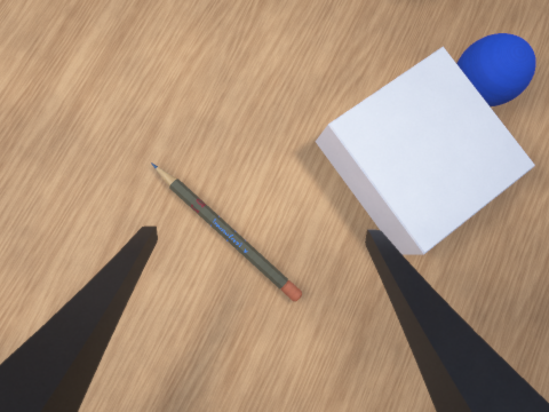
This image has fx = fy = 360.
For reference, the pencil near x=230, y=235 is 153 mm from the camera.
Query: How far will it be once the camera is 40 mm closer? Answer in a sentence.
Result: Going by the figure you gave, it's 113 mm.
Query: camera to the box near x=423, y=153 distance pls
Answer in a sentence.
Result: The range from the camera to the box near x=423, y=153 is 150 mm.
